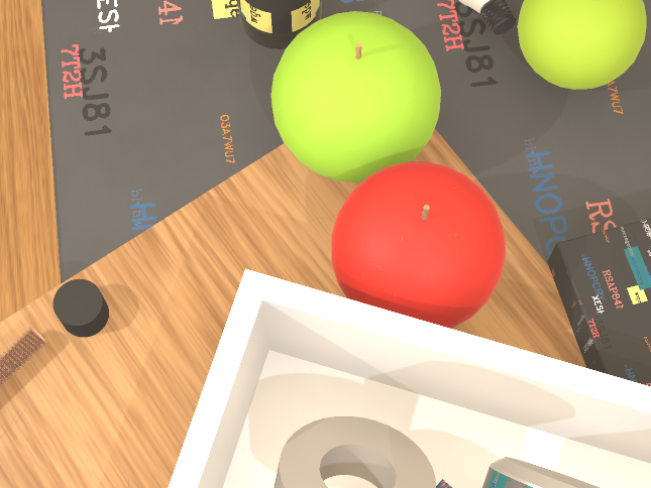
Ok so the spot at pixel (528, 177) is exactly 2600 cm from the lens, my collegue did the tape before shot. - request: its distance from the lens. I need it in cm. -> It looks closer to 58.2 cm, so I'd double-check that 2600 cm.
